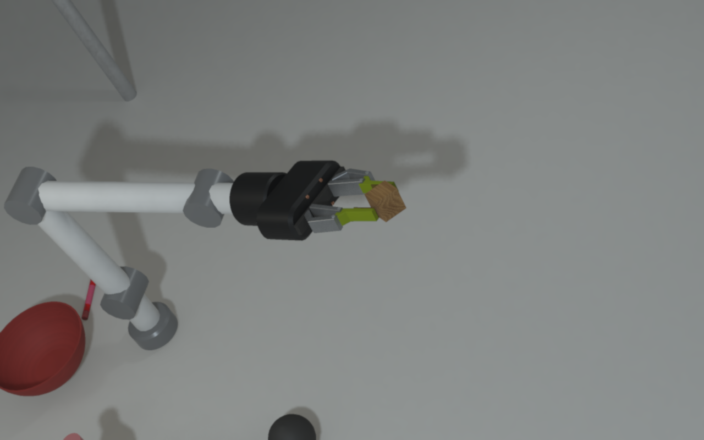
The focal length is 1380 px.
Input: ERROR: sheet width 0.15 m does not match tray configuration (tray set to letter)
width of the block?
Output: 0.04 m
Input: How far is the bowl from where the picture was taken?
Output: 2.23 m
